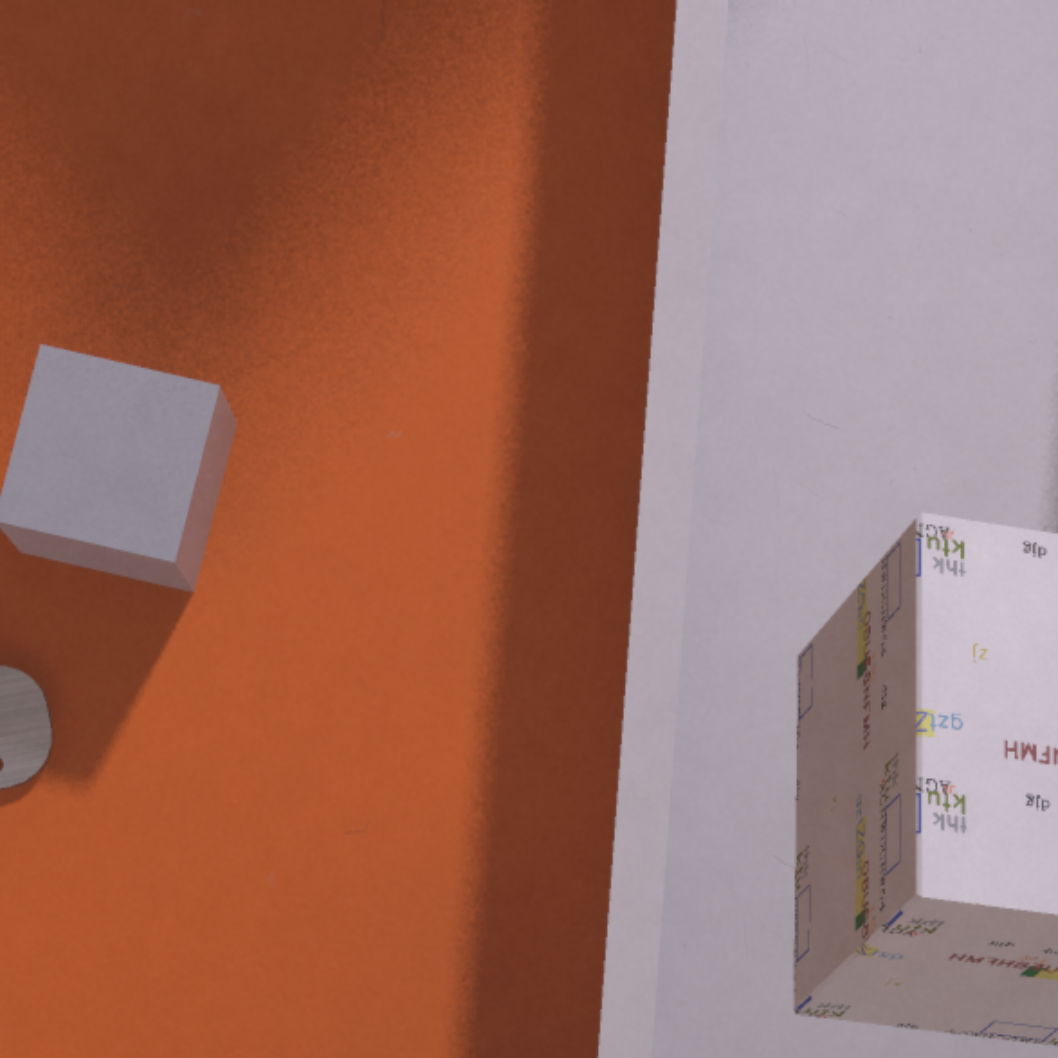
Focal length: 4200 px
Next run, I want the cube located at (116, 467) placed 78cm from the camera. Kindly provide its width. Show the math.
Distance from the camera ≈ 90.1 cm
Edge pixels: (15, 442), (218, 493)
Size in the image = √((218 − 15)² + (493 − 442)²) = 209 px
Real size = distance from the camera × size in the image ÷ focal length = 90.1 × 209 ÷ 4200 = 4.5 cm
